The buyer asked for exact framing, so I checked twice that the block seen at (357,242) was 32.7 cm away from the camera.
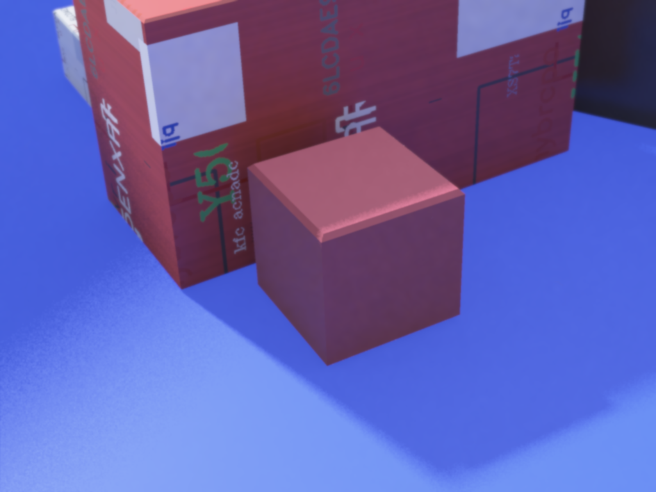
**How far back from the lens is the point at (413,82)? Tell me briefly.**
That's 39.4 cm.

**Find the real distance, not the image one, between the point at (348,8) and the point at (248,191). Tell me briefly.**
It comes to 7.1 cm.

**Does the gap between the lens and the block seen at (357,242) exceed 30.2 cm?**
Yep.

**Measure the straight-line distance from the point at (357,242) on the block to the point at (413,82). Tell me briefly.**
Straight line: 9.1 cm.

